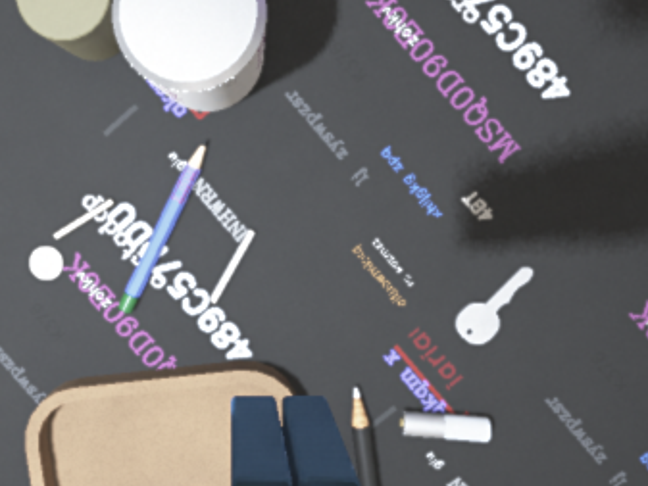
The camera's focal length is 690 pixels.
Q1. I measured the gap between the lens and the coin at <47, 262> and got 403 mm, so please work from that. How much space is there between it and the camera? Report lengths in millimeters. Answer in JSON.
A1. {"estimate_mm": 403}

